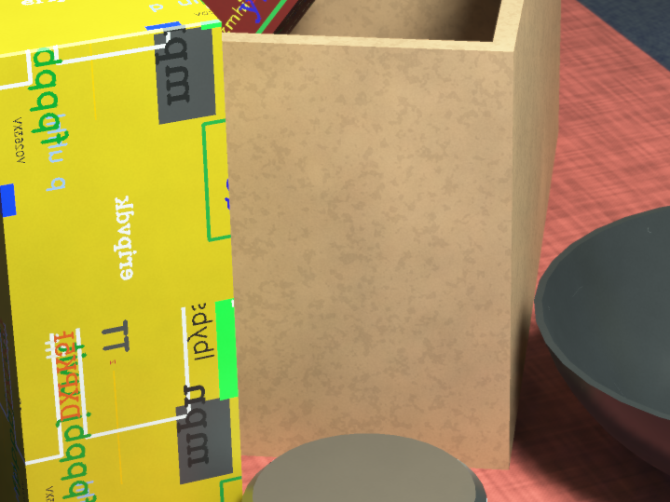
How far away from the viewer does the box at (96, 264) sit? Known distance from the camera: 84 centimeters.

84 centimeters

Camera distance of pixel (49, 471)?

approx. 87 centimeters

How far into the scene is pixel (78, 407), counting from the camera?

approx. 86 centimeters

